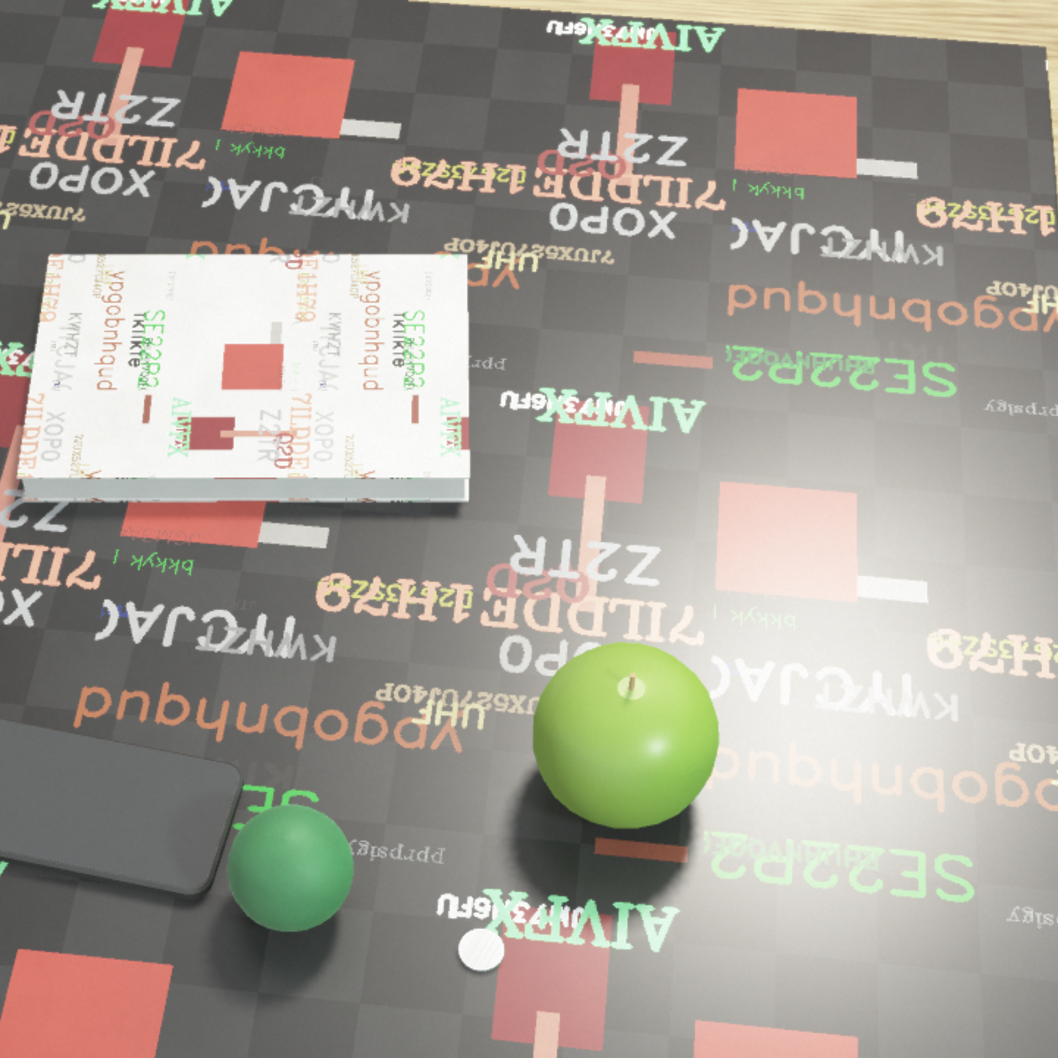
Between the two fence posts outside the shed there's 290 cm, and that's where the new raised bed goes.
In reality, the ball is 5.3 cm wide.
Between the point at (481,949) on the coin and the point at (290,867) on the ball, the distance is 9.6 cm.
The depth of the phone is 100.7 cm.
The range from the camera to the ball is 93.9 cm.
